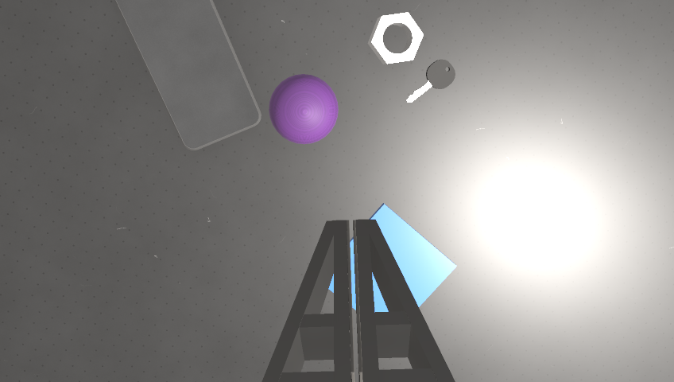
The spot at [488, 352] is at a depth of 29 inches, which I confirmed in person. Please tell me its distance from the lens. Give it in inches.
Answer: 29 inches
